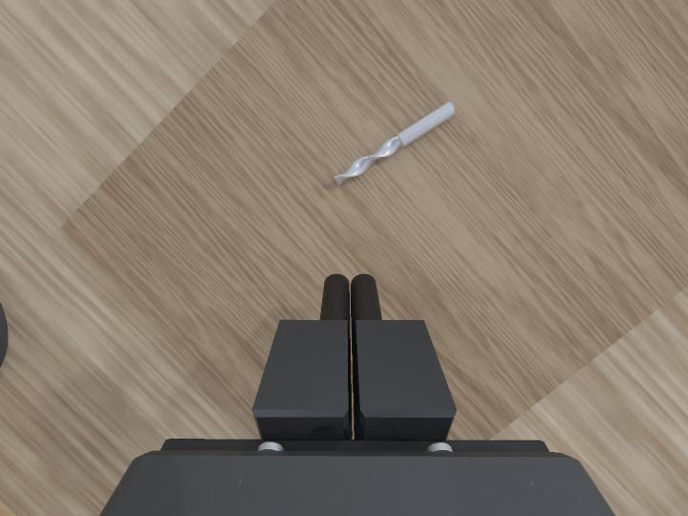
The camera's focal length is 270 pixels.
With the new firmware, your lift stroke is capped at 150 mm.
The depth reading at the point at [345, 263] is 149 mm.
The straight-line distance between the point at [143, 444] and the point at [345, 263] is 170 mm.
